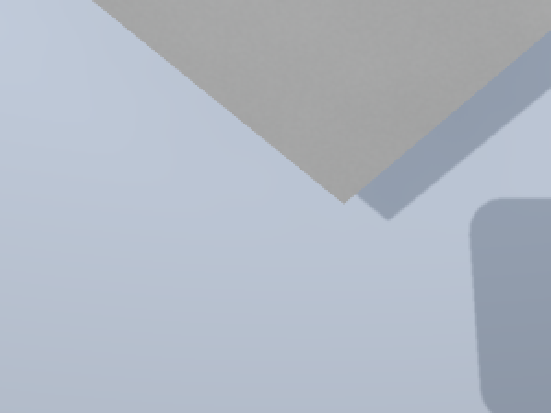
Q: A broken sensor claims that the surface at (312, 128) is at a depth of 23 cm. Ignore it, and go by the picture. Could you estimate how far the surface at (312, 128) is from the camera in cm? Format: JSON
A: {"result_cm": 18.3}
